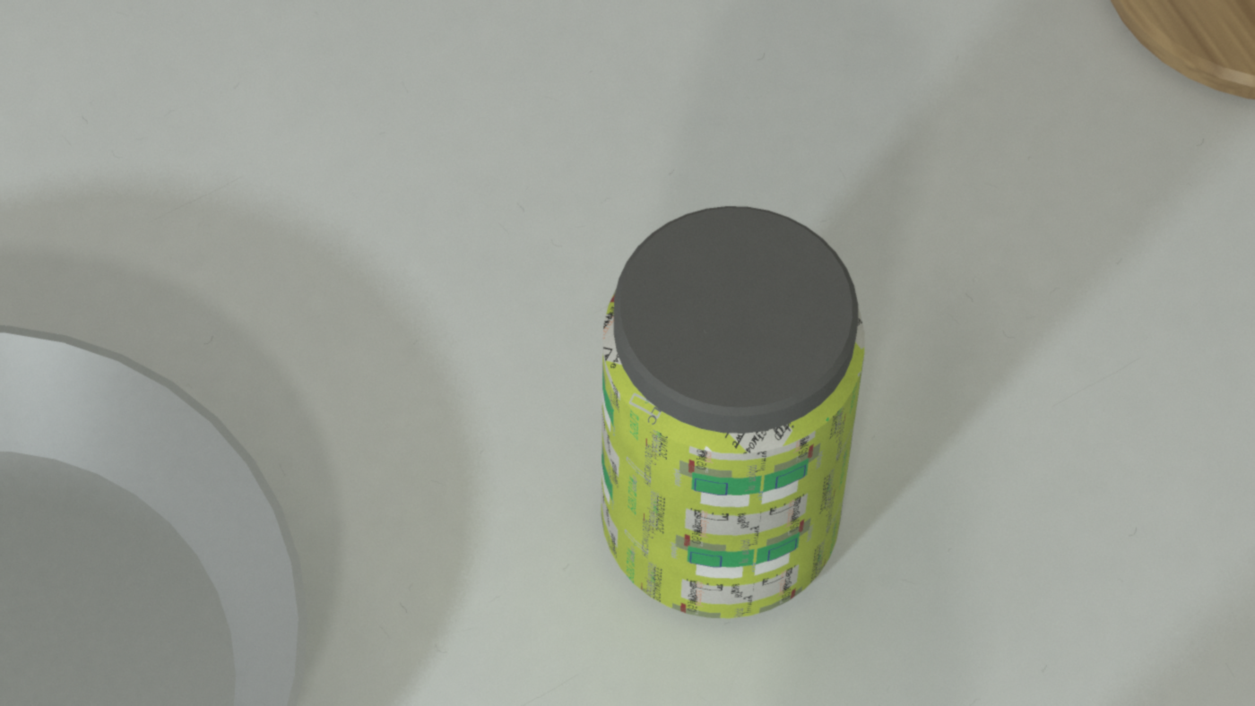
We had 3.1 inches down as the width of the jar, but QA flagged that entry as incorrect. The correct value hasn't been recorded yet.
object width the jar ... 3.2 inches
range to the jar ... 40 inches
